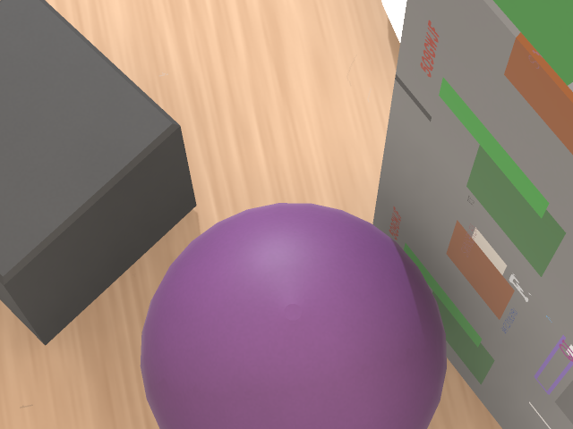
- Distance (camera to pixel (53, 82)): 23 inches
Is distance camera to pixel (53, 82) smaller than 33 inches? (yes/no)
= yes
